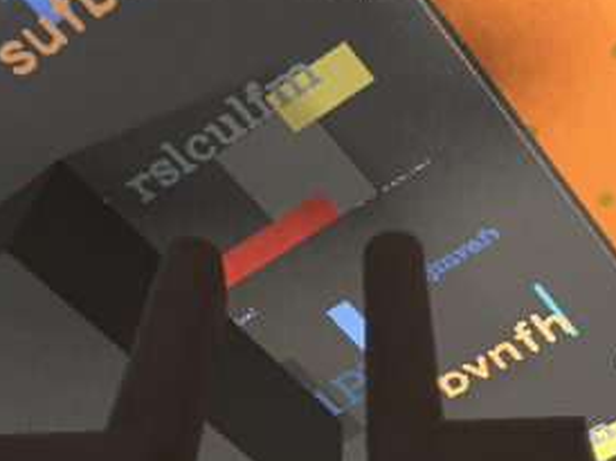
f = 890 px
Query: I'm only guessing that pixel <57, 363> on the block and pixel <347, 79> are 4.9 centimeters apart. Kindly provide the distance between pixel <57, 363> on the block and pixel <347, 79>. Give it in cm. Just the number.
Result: 6.6
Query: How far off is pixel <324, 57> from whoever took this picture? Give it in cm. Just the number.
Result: 14.8
